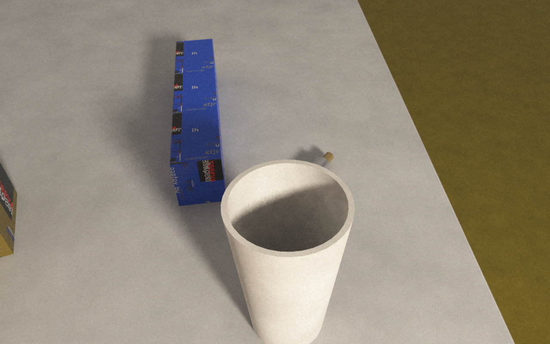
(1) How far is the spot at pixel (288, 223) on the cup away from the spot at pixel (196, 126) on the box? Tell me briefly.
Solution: Roughly 14.2 cm.
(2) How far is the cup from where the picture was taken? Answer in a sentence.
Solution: I'd say 27.7 cm.
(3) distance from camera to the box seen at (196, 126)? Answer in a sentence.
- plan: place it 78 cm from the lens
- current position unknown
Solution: The box seen at (196, 126) sits about 37.8 cm away.
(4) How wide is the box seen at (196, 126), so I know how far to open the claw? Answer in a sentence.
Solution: That'd be about 3.9 cm.
